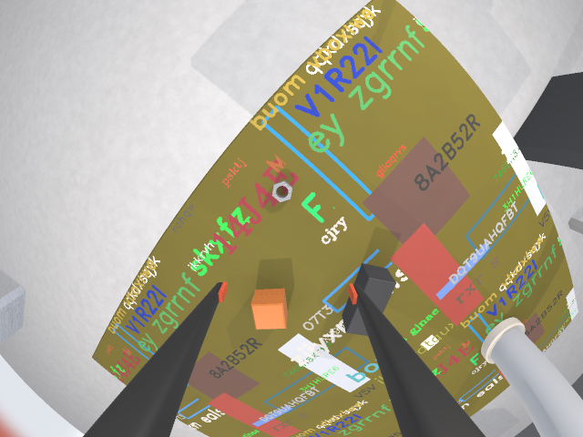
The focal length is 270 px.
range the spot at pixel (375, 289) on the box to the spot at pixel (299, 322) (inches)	4.5
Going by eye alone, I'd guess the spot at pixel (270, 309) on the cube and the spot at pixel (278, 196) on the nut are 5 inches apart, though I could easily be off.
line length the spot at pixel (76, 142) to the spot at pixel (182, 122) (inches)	27.5
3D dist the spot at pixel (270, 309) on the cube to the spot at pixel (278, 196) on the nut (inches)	4.8
